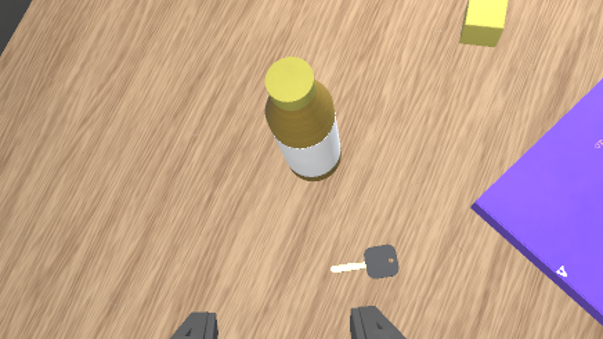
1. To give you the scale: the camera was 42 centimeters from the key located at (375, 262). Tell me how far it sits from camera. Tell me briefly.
42 centimeters.
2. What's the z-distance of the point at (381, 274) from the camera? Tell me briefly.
That's 41.7 centimeters.
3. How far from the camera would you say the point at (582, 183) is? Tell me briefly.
40.1 centimeters.
